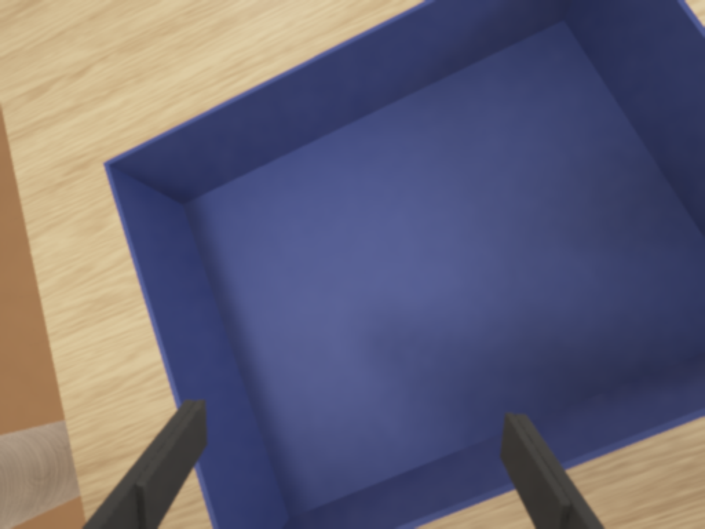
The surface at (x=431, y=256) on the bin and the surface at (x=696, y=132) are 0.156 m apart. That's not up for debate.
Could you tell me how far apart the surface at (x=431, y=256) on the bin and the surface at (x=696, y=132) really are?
0.156 m.
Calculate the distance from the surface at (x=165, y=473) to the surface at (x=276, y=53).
0.312 m.
